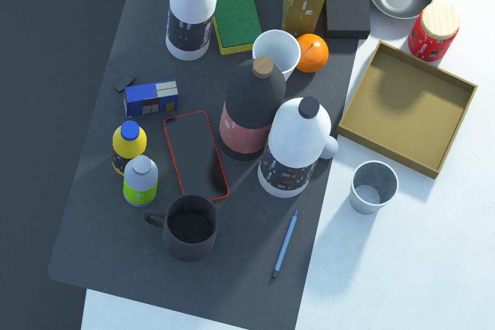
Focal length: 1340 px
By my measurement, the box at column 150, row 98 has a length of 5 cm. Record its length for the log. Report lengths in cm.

5 cm

